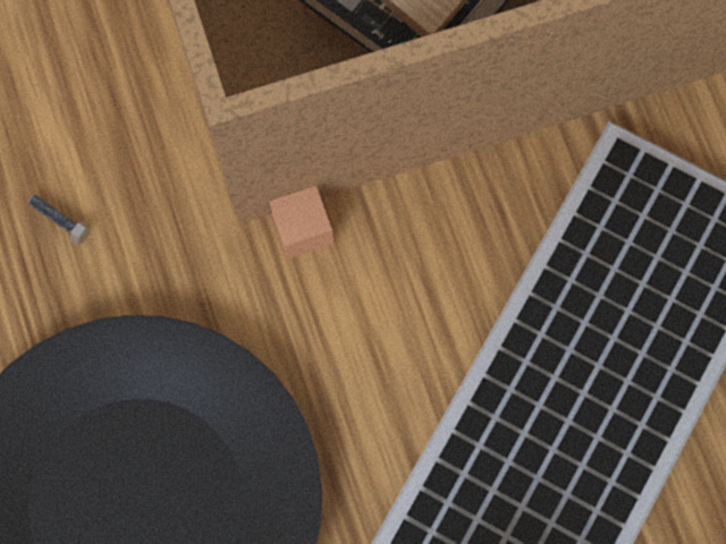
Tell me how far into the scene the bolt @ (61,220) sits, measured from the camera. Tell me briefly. About 948 millimeters.
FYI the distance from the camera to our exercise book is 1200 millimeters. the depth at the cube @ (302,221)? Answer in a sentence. It's roughly 926 millimeters from the lens.
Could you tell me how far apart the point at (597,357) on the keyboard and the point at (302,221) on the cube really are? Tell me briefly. roughly 191 millimeters
